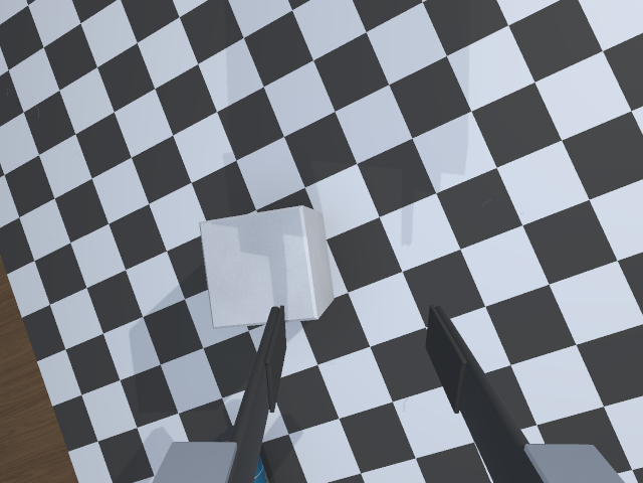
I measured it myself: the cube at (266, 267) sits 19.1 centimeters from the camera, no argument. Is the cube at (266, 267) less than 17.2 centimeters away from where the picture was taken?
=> no
